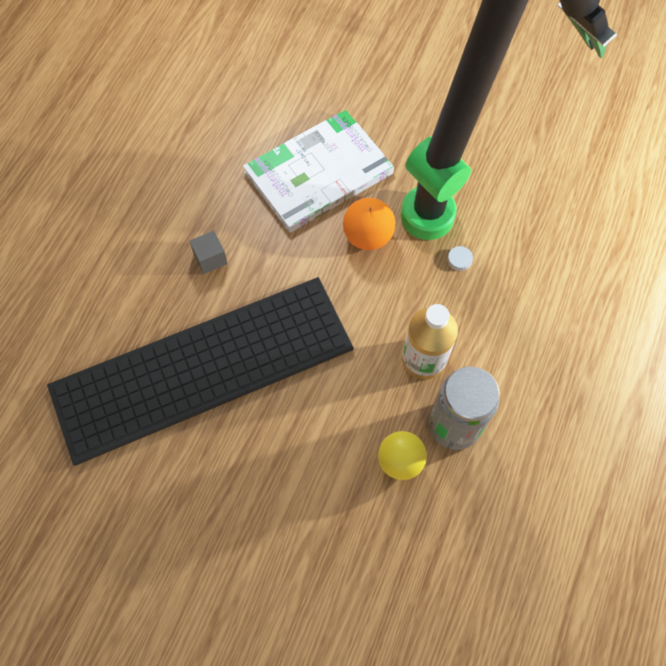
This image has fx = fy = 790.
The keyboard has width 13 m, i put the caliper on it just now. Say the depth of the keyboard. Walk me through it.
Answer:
13 m can't be right, so I'll go by the picture.
True size ≈ 12.9 cm
Endpoints: (182, 331), (214, 408)
Apparent size = √((214 − 182)² + (408 − 331)²) = 83 px
Depth = focal length × true size / apparent size = 790 × 12.9 / 83 = 122.8 cm
